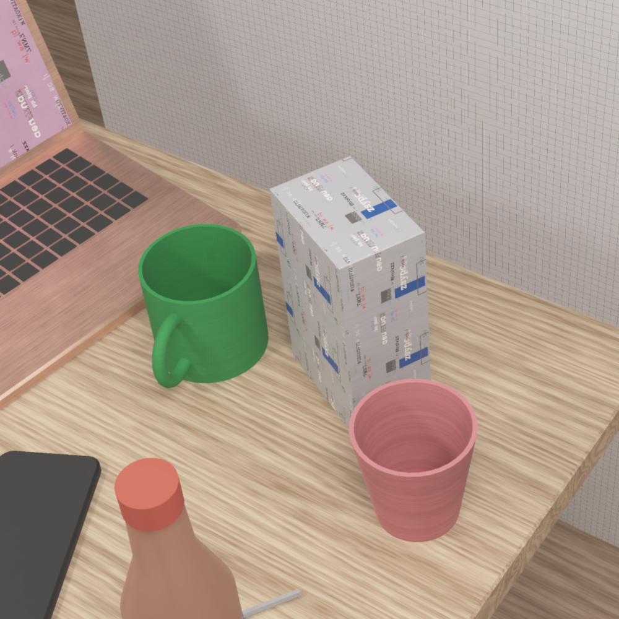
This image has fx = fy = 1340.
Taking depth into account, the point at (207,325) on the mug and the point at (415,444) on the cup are 6.7 in apart.
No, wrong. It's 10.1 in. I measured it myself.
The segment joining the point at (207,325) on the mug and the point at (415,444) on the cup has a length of 10.1 in.
